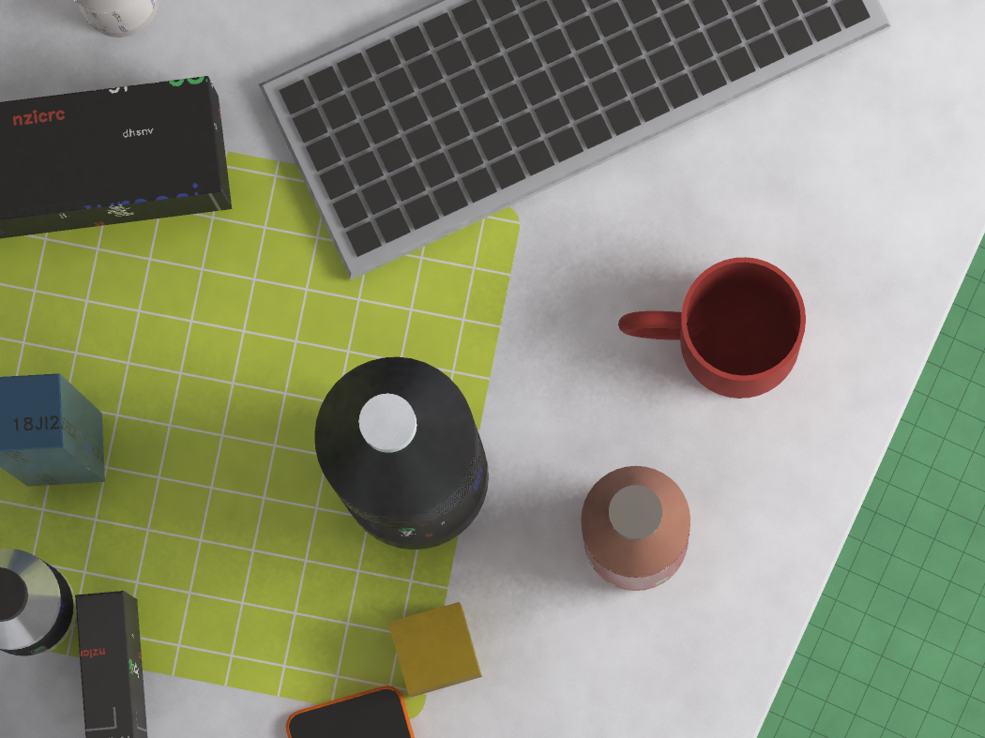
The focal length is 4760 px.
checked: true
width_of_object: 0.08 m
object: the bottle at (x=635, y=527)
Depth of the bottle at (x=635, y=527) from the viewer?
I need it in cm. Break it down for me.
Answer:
True size ≈ 8.0 cm, as given
Endpoints: (582, 528), (689, 528)
Apparent size = 689 - 582 = 107 px
Distance = focal length · true size / apparent size = 4760 · 8.0 / 107 = 355.9 cm
